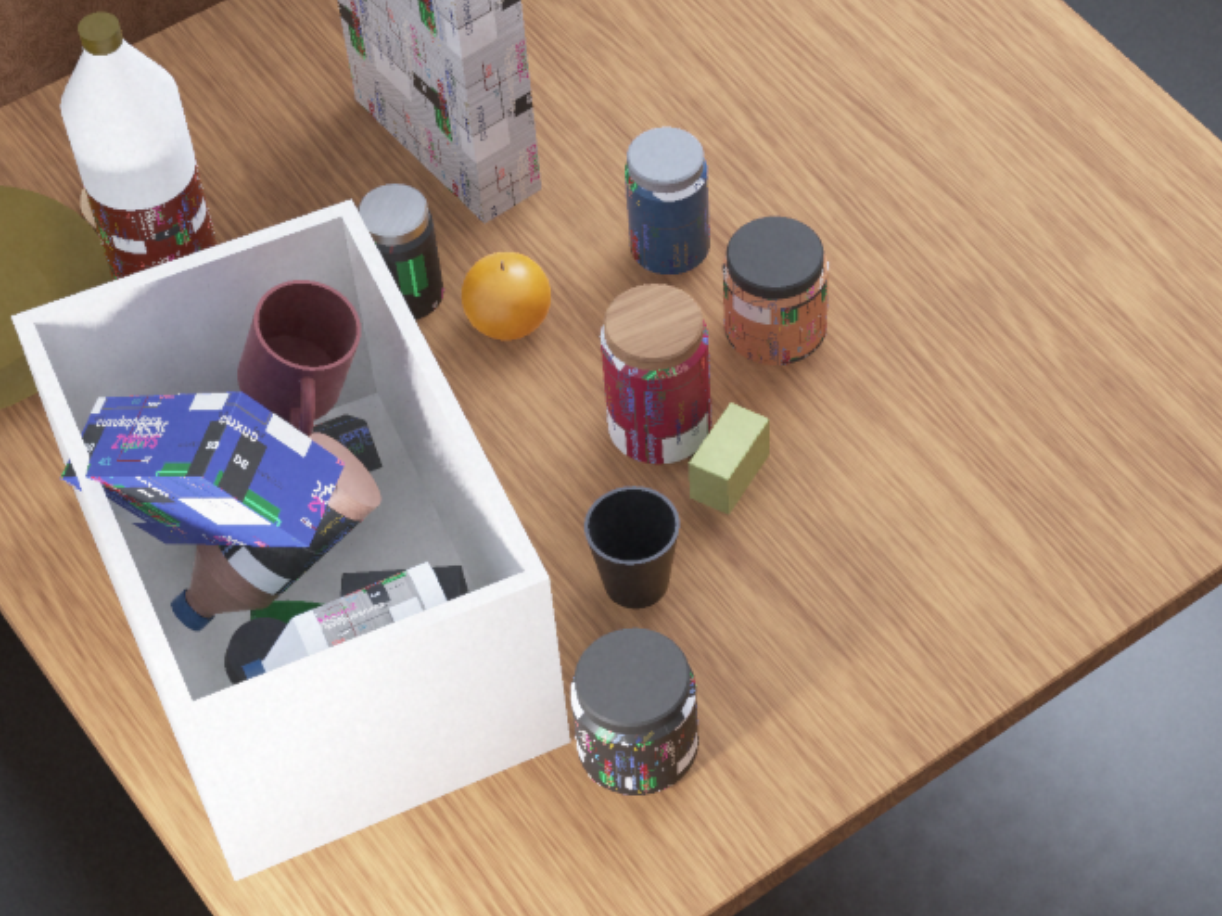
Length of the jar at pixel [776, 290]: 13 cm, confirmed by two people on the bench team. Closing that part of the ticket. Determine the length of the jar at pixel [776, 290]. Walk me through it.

Actual size = 13.0 cm, as given
Answer: 13.0 cm
